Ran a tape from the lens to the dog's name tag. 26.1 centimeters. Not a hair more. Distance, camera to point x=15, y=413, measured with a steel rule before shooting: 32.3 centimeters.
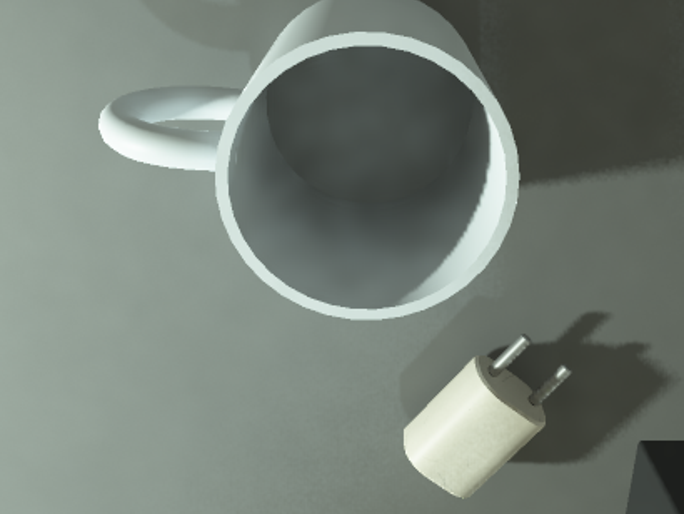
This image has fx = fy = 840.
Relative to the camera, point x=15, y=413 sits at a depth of 32.3 centimeters.
